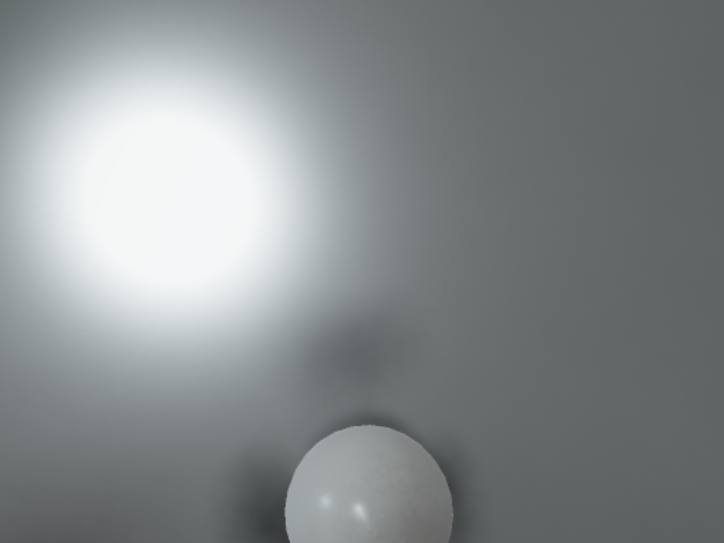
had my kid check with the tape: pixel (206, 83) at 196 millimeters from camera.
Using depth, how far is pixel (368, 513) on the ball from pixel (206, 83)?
Roughly 124 millimeters
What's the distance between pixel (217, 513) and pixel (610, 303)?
Roughly 121 millimeters
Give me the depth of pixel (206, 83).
196 millimeters
